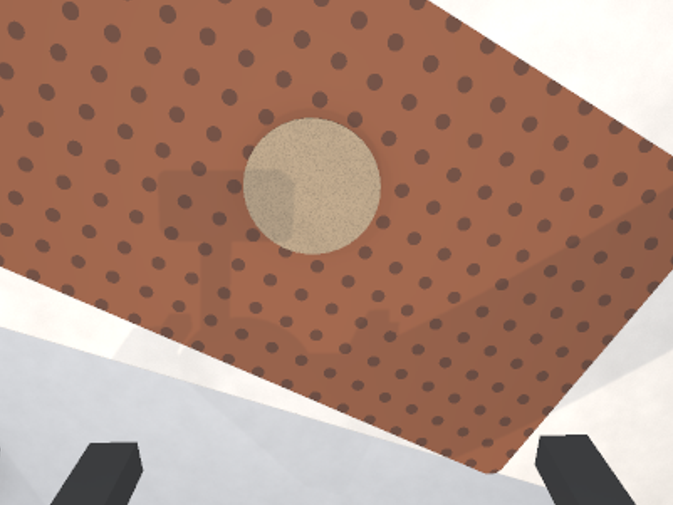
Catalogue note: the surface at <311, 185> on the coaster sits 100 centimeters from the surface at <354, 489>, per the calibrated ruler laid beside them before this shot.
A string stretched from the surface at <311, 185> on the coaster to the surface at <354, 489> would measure 100 centimeters.
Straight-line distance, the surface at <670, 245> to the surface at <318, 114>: 18.8 centimeters.
